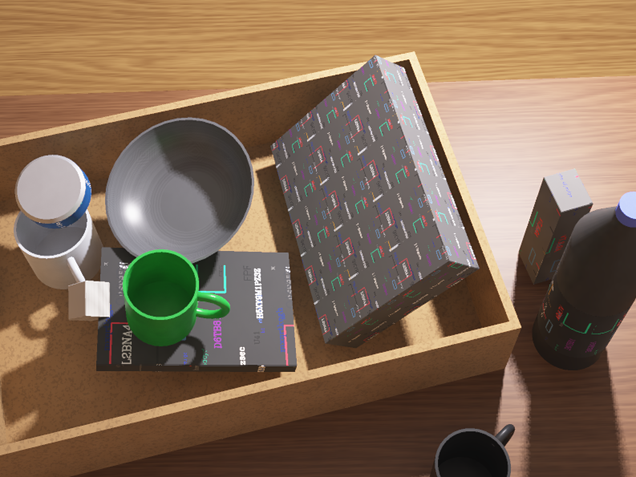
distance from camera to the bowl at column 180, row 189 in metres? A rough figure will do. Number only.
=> 1.22
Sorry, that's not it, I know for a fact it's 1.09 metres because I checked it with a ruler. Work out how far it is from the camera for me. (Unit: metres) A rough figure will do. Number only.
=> 1.09
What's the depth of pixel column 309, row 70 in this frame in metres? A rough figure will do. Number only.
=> 2.09
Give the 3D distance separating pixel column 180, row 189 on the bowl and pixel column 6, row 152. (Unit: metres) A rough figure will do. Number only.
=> 0.2
